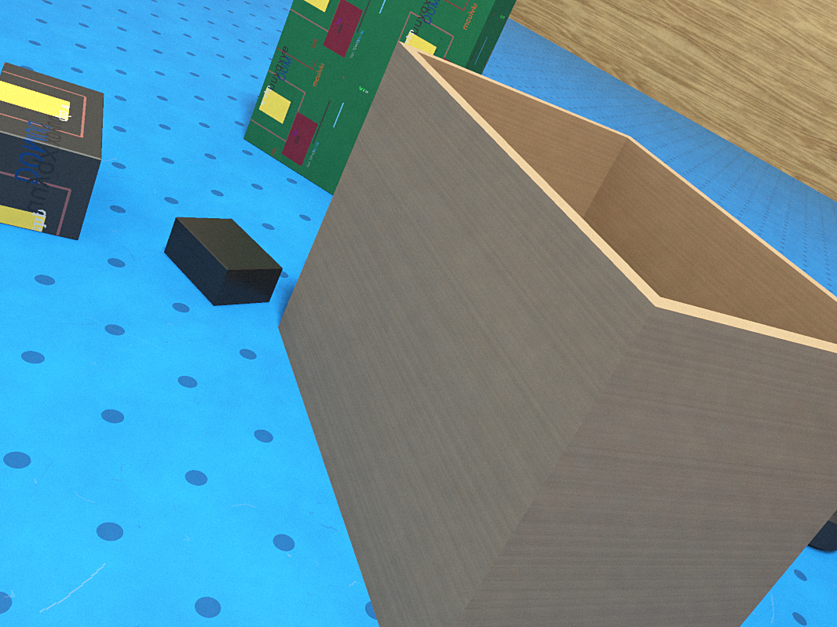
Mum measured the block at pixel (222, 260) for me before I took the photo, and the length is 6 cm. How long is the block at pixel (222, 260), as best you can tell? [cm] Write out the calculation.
Real size ≈ 6.0 cm (as stated)
No estimate is needed, so the answer is 6.0 cm.
